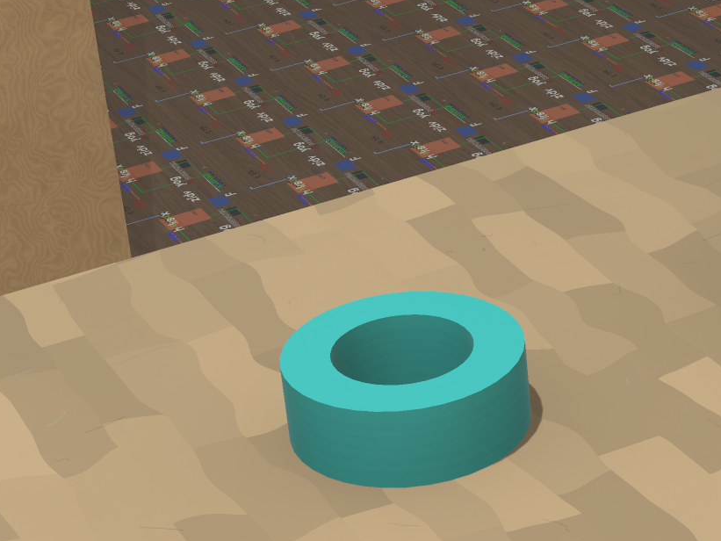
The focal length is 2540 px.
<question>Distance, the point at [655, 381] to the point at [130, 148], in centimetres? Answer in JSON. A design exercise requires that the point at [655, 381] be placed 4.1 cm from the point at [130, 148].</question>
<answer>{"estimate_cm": 251.3}</answer>
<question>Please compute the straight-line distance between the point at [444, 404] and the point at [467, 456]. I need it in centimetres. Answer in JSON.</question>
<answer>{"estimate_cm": 1.5}</answer>
